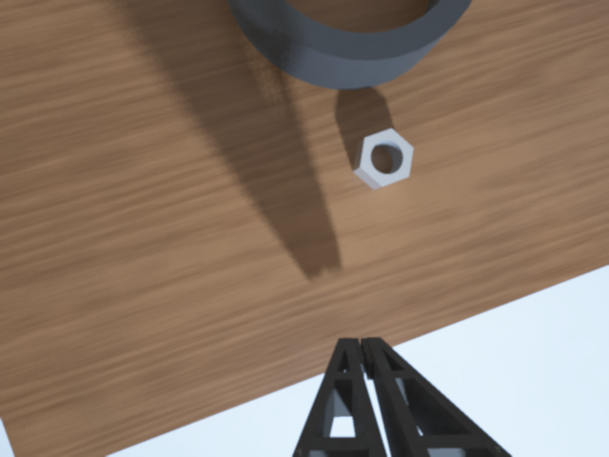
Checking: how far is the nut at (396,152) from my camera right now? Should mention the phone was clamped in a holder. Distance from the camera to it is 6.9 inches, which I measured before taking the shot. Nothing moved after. 6.9 inches
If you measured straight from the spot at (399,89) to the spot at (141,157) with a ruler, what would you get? 5.3 inches
